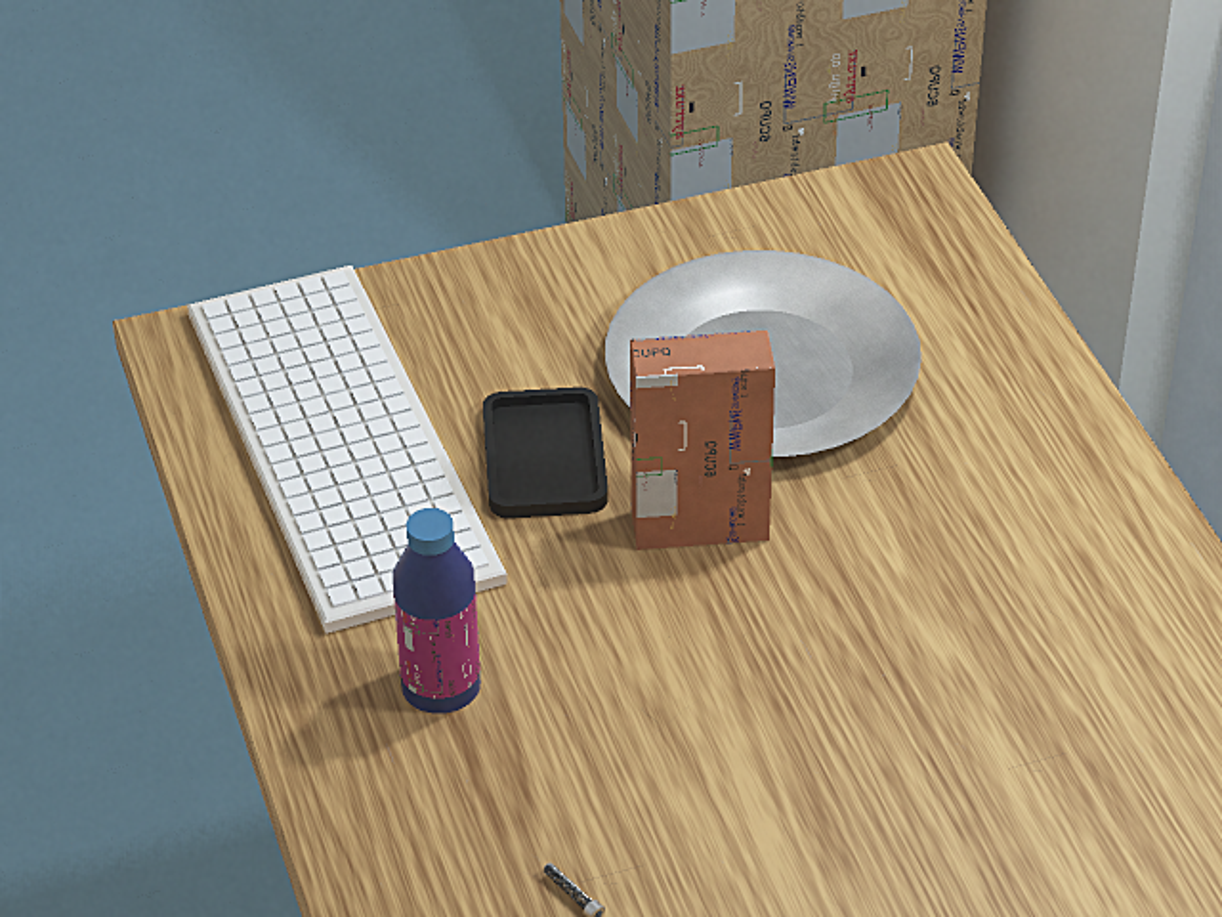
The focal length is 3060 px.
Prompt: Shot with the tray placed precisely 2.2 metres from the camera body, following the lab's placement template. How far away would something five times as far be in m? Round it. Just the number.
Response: 11

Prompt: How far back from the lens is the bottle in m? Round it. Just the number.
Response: 2

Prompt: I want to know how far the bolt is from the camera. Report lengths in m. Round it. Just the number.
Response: 1.9

